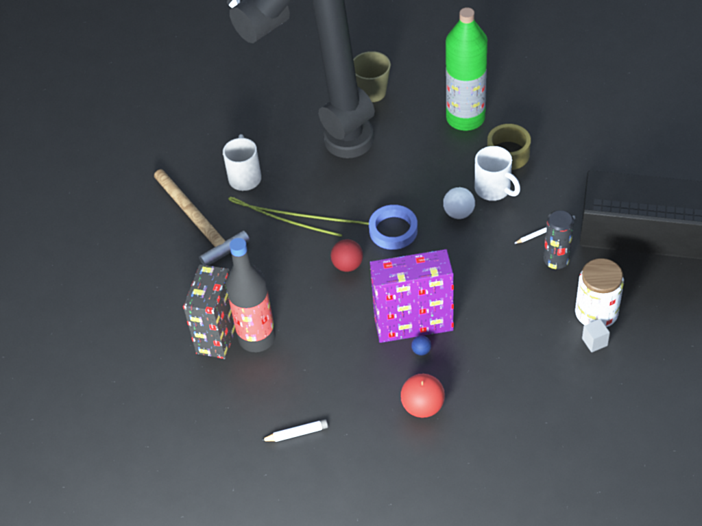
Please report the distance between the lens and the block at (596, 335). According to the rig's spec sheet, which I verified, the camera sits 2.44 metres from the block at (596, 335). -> 2.44 metres
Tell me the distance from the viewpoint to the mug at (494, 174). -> 2.65 metres
